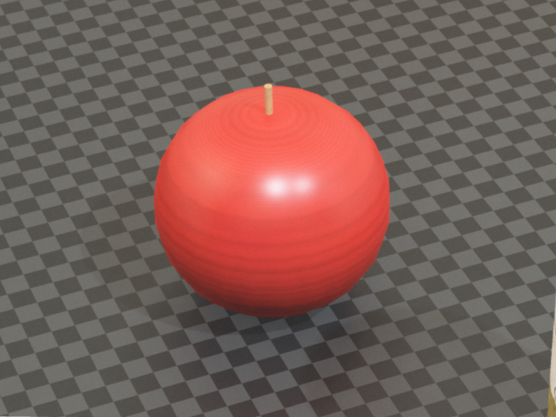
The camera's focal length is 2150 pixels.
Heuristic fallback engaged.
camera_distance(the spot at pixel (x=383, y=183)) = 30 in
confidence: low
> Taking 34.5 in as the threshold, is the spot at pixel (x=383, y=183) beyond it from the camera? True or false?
false
